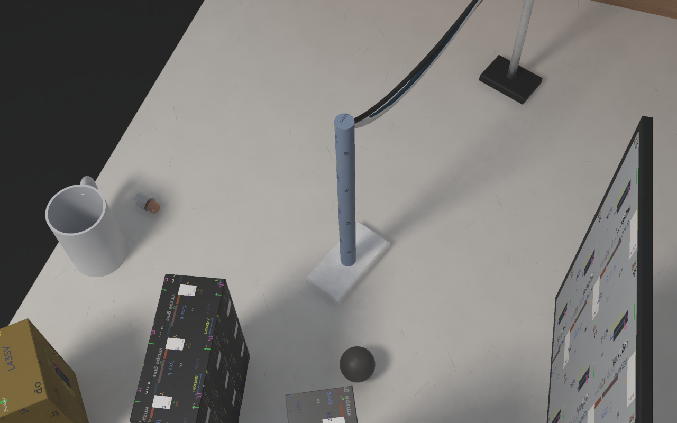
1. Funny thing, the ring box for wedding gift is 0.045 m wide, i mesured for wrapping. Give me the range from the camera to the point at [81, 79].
2.05 m
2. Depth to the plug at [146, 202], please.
1.1 m
